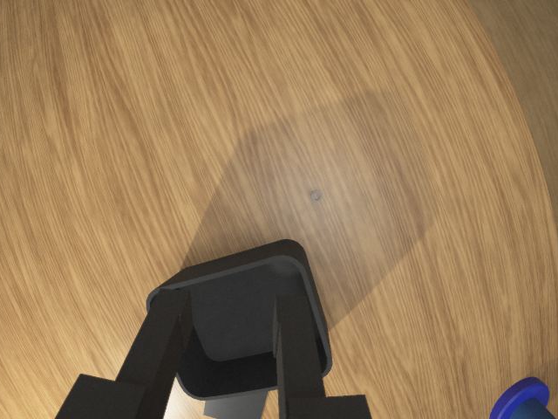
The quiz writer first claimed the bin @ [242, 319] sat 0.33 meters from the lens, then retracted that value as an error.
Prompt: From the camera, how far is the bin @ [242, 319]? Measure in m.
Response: approximately 0.3 meters

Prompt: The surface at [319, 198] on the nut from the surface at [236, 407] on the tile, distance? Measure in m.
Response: approximately 0.24 meters

